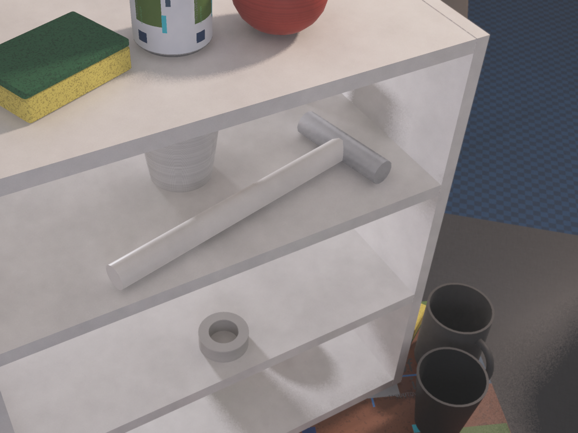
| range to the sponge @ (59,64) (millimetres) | 572 |
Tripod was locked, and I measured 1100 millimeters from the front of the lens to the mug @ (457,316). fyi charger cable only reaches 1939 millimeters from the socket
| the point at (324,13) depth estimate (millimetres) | 717 |
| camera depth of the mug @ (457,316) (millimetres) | 1100 |
